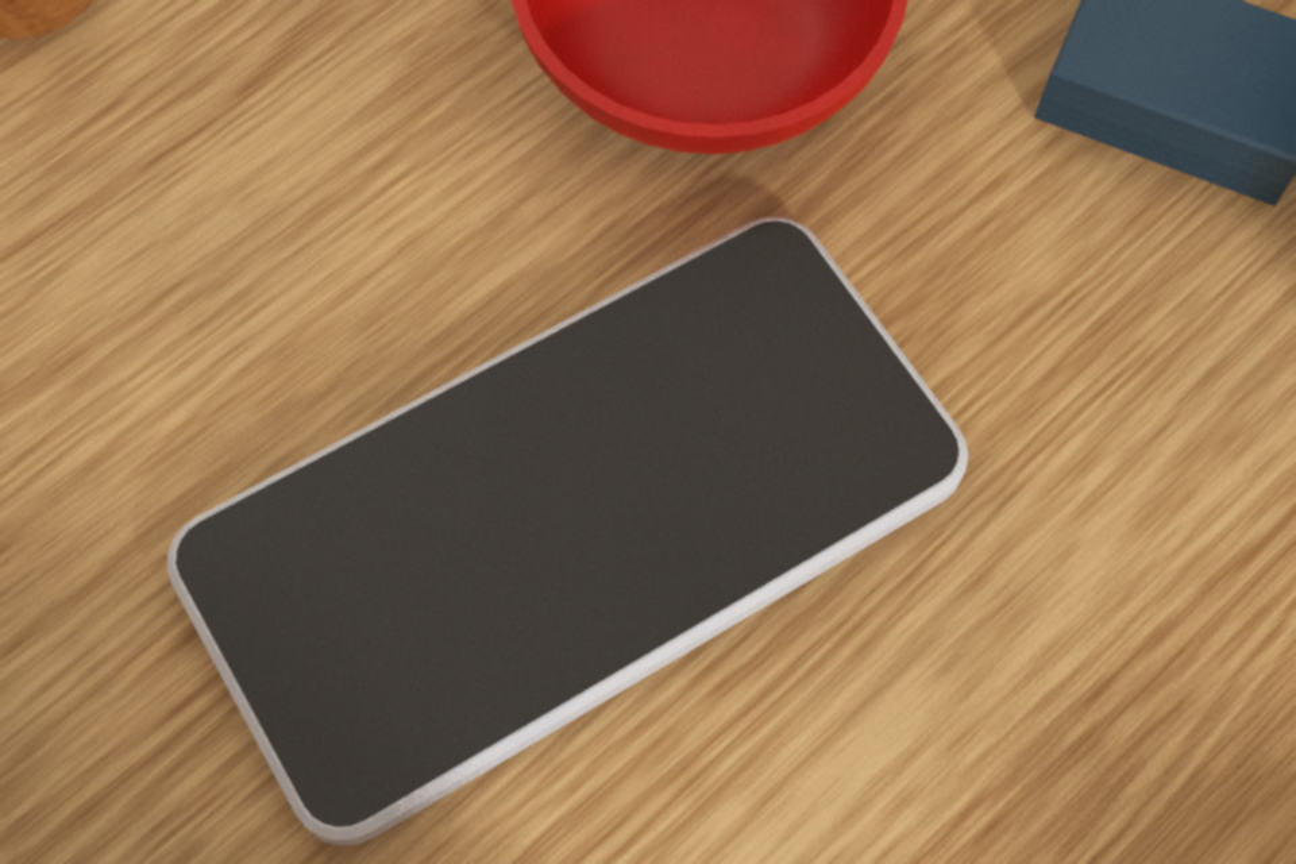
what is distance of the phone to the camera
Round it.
14 inches

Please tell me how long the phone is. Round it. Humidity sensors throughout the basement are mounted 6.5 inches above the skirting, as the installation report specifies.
6 inches

